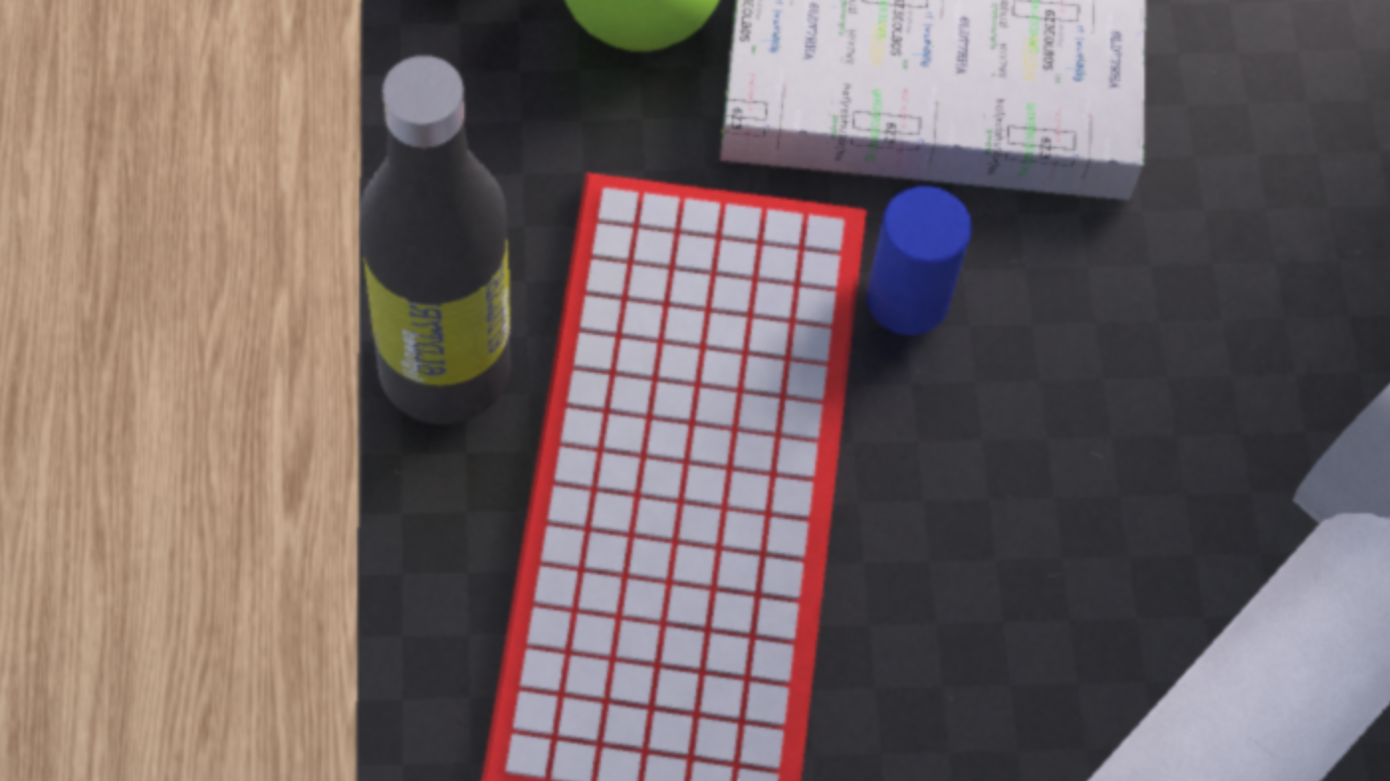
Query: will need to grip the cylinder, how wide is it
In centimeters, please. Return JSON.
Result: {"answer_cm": 3.6}
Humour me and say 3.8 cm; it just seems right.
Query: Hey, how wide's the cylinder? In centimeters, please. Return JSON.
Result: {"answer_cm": 3.6}
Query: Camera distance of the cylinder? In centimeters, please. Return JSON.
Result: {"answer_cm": 113.9}
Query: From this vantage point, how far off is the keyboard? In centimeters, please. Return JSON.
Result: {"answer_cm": 114.6}
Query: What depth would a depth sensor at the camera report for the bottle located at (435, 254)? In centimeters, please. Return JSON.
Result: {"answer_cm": 105.3}
